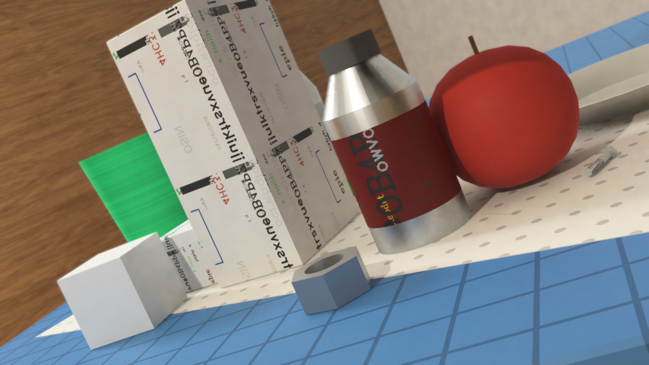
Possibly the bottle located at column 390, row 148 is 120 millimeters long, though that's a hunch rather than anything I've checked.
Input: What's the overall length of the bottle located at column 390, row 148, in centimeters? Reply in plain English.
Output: I'd put the bottle located at column 390, row 148 at 10.8cm.
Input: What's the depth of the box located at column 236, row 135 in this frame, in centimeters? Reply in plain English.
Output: It's 43.8cm away.
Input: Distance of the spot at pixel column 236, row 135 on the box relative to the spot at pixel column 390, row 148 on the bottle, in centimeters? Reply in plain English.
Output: About 10.5cm, straight-line.
